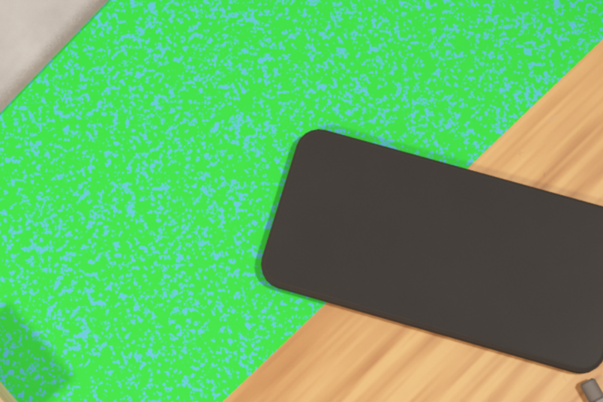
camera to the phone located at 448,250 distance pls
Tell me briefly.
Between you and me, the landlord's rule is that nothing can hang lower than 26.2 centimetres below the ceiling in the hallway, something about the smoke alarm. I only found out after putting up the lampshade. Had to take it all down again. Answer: About 57.7 centimetres from the camera.
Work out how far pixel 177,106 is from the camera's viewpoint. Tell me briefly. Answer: Depth: 60.6 centimetres.
